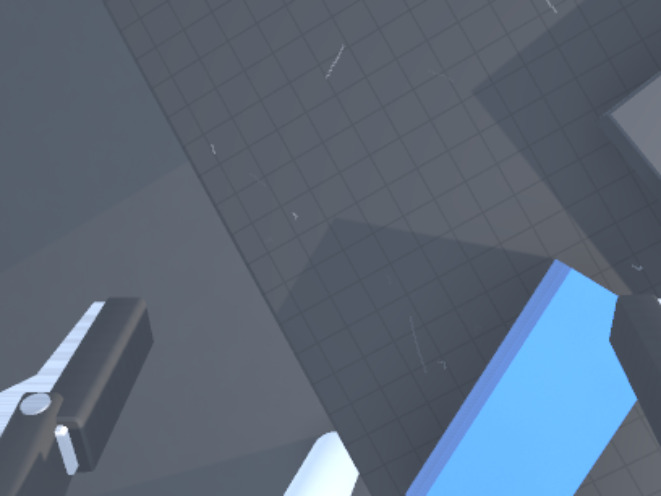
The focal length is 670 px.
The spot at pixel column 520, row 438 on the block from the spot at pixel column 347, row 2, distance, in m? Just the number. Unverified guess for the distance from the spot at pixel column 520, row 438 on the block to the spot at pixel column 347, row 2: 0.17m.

0.157

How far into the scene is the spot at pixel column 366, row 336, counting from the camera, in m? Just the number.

0.242

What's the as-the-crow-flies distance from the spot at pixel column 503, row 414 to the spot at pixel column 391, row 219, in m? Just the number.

0.076

